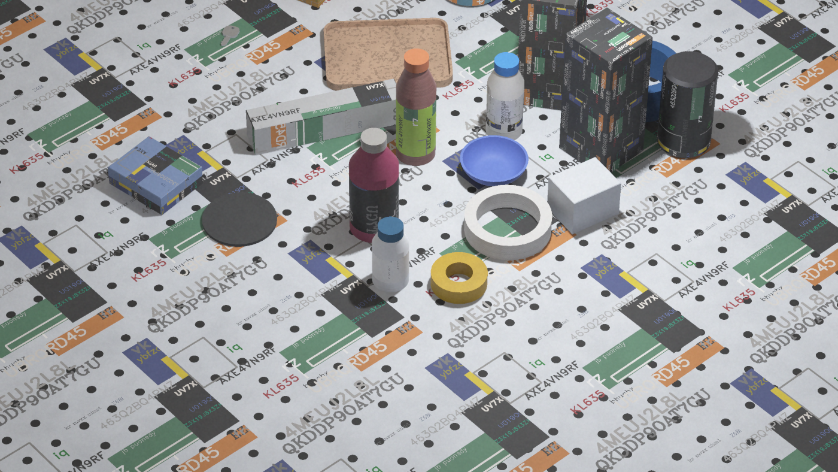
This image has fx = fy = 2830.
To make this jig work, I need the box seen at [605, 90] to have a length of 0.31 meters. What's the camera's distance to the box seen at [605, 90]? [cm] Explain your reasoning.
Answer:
Actual size ≈ 18.3 cm
Edges: (598, 160), (611, 10)
Apparent size = √((611 − 598)² + (160 − 10)²) = 151 px
Depth = focal length × actual size ÷ apparent size = 2830 × 18.3 ÷ 151 = 343.0 cm
